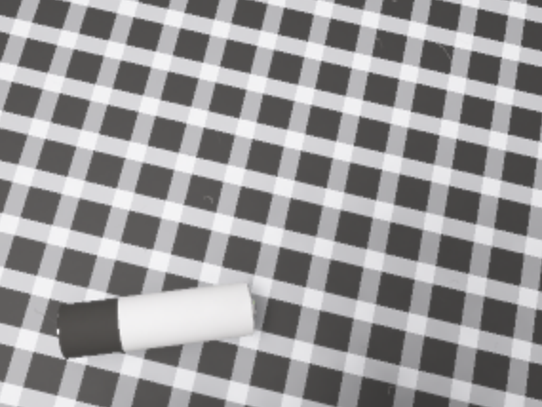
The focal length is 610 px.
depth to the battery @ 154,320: 15.2 cm.
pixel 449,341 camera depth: 17.4 cm.
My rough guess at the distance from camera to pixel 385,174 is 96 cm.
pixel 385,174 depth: 18.3 cm.
